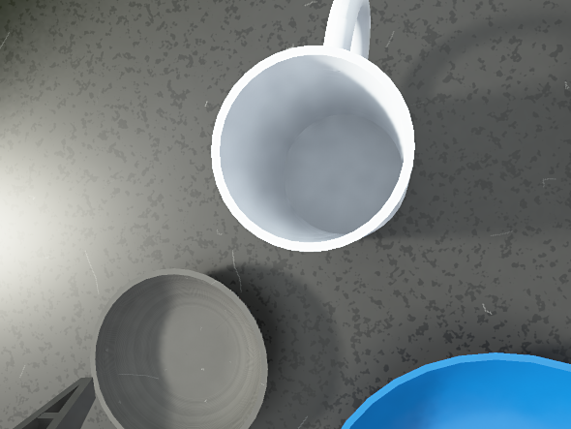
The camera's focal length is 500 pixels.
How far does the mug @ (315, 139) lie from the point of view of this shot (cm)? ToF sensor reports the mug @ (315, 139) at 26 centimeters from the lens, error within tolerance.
26
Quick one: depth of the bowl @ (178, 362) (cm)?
27.6
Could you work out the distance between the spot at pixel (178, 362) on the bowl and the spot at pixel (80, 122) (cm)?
14.9
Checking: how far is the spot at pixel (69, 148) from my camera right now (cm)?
29.6
